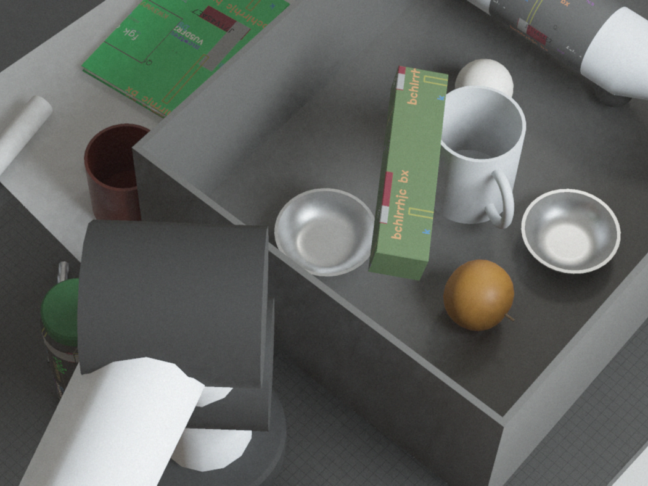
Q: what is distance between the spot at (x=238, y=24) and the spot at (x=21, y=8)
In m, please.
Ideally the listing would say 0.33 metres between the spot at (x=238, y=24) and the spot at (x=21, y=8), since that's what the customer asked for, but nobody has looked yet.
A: Roughly 0.43 metres.
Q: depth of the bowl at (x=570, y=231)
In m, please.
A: Roughly 1.6 metres.
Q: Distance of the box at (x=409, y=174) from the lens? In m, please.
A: Roughly 1.46 metres.
